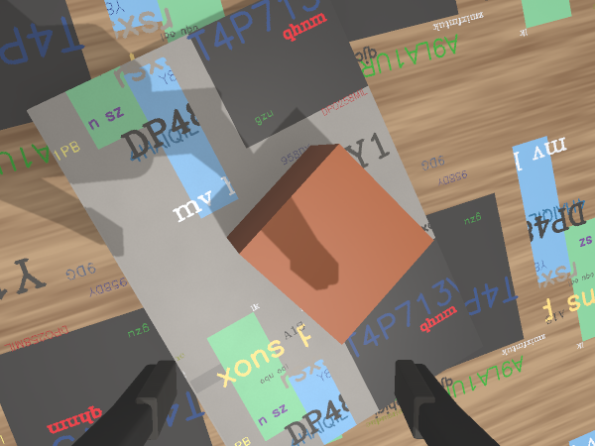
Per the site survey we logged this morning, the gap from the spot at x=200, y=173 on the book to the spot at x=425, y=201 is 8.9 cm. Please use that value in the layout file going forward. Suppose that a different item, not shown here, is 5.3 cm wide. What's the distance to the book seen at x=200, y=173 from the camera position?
roughly 18.5 cm

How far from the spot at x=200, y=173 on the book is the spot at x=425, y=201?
8.9 cm

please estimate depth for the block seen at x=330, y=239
roughly 16.4 cm

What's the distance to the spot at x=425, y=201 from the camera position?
roughly 21.4 cm

